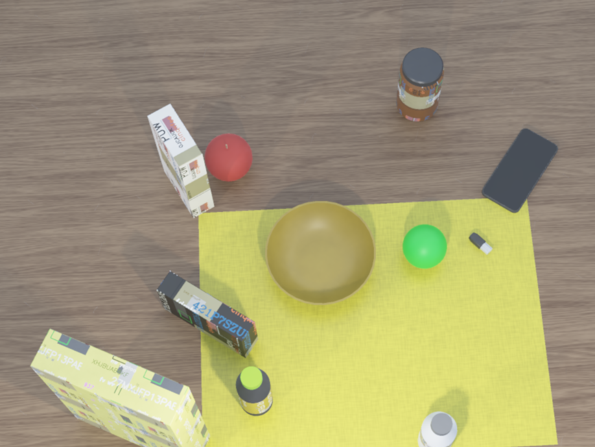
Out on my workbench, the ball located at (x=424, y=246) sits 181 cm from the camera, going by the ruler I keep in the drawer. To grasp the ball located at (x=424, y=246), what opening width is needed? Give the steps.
Distance = 181.0 cm (from the question)
Endpoints: (402, 246), (446, 246)
Span in pixels = 446 - 402 = 44 px
Focal length ≈ 1180 px
Physical span = distance · span in pixels / focal length = 181.0 · 44 / 1180 = 6.7 cm
